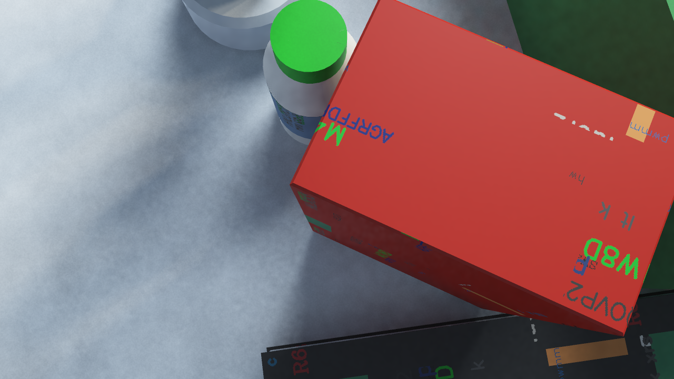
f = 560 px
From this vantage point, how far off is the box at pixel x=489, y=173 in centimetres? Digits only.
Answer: 15.3
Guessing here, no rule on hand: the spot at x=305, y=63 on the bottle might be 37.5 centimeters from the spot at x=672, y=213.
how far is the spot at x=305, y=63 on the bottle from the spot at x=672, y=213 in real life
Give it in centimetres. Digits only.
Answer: 15.2
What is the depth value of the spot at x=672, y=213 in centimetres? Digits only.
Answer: 21.6
